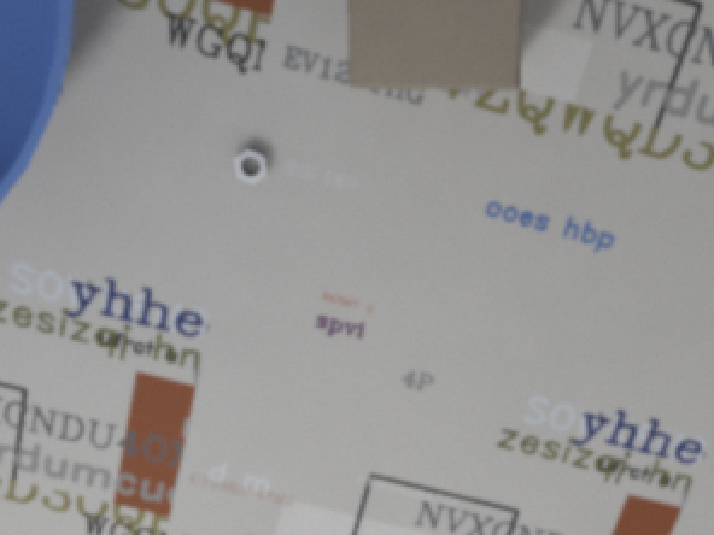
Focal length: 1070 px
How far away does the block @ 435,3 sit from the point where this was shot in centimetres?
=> roughly 29.2 cm
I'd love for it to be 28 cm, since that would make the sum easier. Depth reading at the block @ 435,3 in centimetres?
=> roughly 29.2 cm
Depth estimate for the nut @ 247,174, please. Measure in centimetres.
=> roughly 34.8 cm
